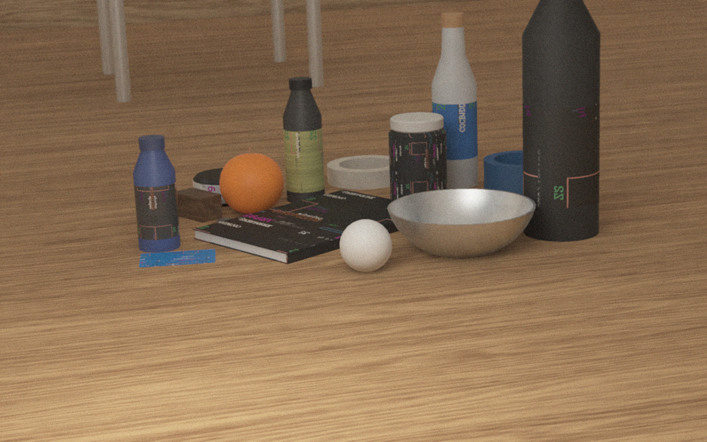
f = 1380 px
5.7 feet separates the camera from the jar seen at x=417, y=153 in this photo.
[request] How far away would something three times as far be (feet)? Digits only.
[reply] 17.1
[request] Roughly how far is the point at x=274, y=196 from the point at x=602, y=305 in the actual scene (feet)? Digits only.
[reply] 1.7
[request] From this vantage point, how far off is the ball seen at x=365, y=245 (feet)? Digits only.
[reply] 4.8
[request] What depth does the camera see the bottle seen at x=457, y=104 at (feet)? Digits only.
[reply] 6
